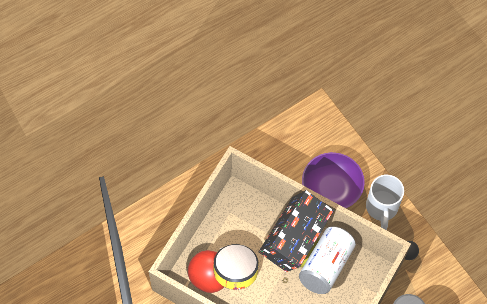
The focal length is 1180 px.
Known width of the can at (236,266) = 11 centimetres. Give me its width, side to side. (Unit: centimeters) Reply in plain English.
You said it's 11 centimetres.
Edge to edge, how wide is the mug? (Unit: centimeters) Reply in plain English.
9 centimetres
